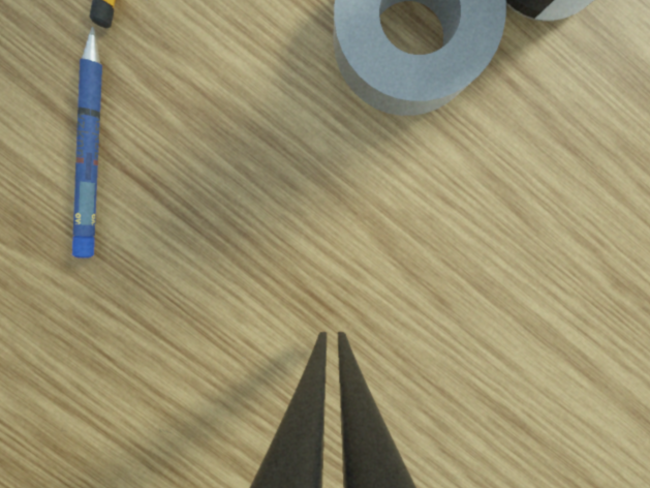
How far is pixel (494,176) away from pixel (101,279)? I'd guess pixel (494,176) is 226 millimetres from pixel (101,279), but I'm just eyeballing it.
About 191 millimetres apart.
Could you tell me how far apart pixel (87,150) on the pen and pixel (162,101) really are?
I'd say 39 millimetres.
